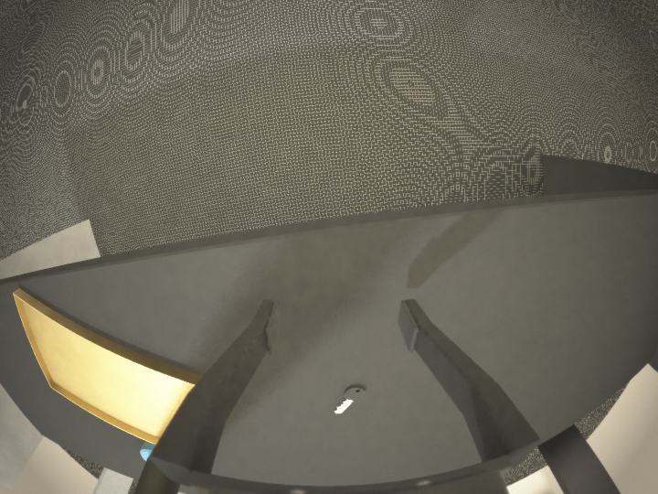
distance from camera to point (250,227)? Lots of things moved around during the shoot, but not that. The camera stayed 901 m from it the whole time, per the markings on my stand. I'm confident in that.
That 901 m doesn't fit this picture. I'd estimate 901 mm.
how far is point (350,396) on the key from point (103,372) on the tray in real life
Approx. 281 mm.
